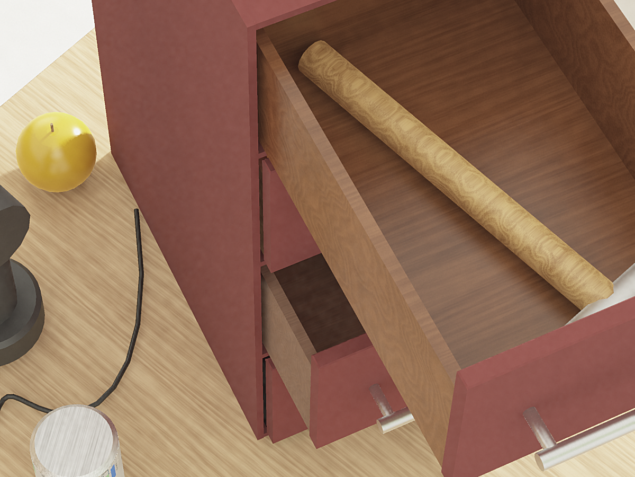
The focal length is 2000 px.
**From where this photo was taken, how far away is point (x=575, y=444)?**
109.7 cm.

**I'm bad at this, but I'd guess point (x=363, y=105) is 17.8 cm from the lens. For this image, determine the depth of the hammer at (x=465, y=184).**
123.7 cm.

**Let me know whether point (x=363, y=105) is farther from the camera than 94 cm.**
Yes.

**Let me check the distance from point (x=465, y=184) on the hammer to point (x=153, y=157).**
41.8 cm.

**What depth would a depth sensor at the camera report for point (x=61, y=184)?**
171.3 cm.

